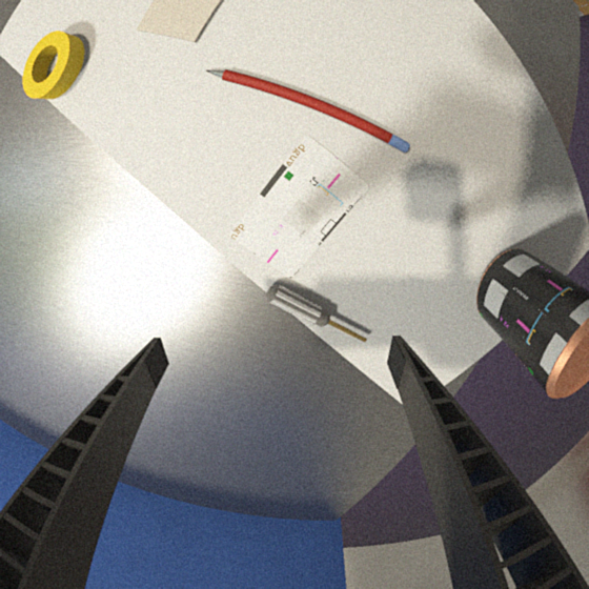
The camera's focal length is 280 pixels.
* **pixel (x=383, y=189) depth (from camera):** 6.9 inches
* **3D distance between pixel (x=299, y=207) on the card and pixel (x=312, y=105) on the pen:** 2.7 inches
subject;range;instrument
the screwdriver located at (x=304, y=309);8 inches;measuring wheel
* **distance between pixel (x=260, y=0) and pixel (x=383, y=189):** 6.3 inches
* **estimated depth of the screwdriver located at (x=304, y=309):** 8 inches
